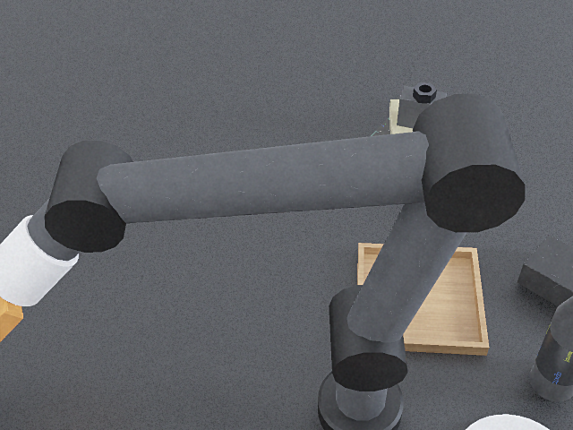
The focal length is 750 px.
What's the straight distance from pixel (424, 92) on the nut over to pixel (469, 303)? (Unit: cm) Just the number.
35.7
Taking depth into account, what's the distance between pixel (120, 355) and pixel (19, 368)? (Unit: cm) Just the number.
13.6
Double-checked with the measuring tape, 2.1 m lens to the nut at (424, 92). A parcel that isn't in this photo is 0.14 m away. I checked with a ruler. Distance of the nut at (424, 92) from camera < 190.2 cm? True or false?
False.
